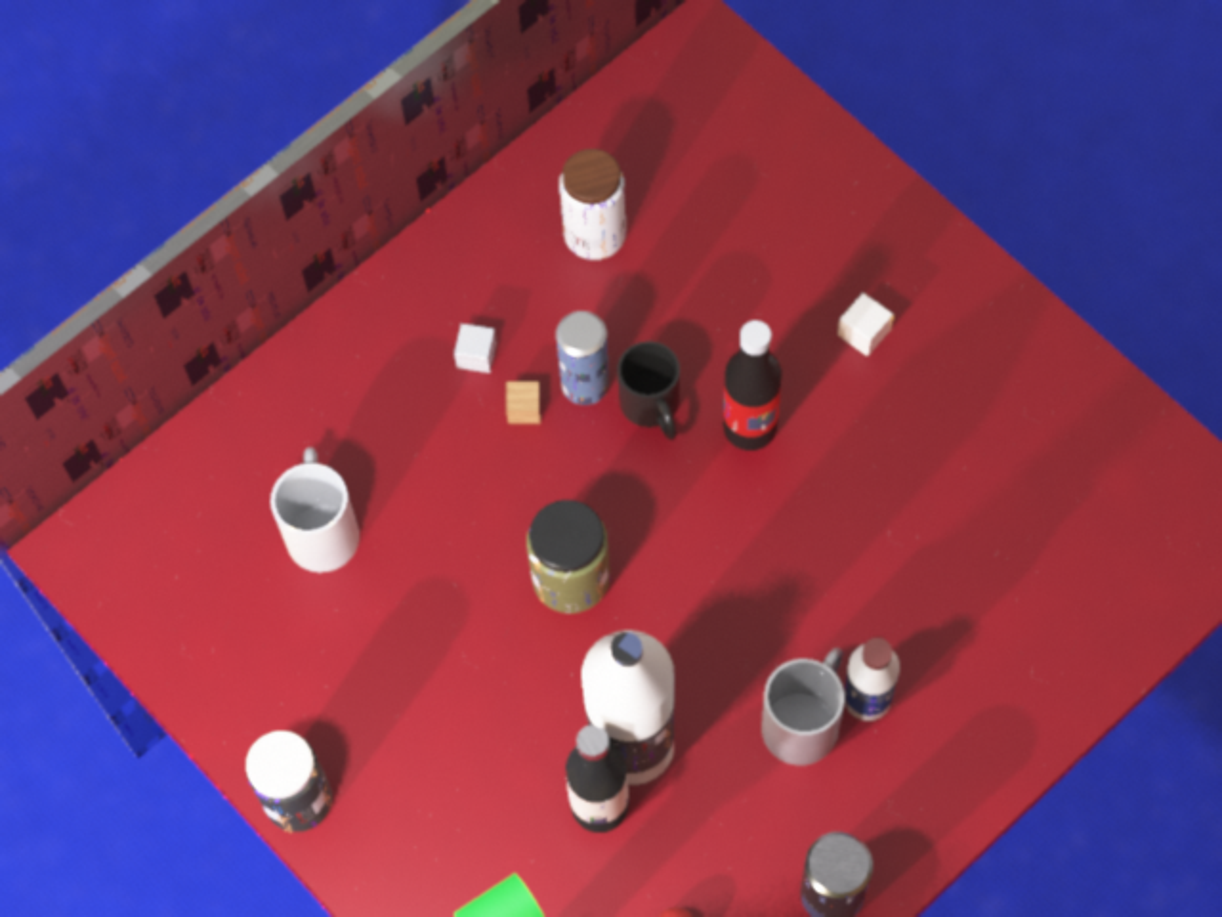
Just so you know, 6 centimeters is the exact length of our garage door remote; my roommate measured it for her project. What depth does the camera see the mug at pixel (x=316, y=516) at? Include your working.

Physical span ≈ 12.2 cm
Edges: (296, 467), (336, 568)
Span in pixels = √((336 - 296)² + (568 - 467)²) = 109 px
Focal length ≈ 2540 px
Distance = focal length × physical span / span in pixels = 2540 × 12.2 / 109 = 284.3 cm
